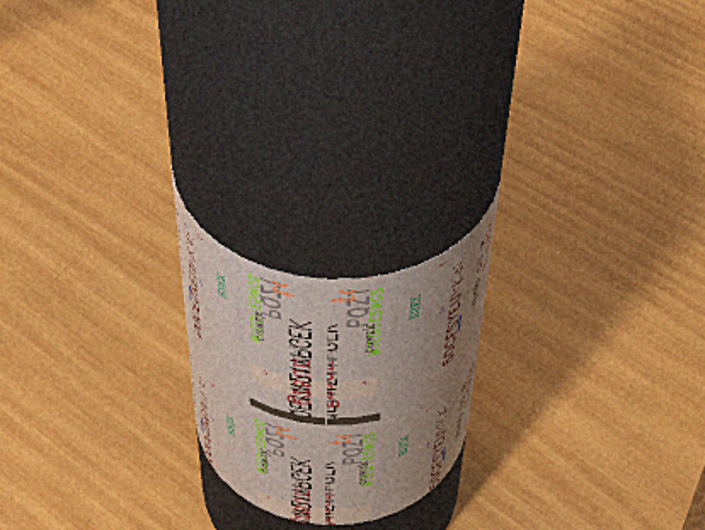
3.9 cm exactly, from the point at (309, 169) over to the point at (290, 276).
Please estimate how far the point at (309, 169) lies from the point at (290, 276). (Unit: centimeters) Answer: 3.9 cm
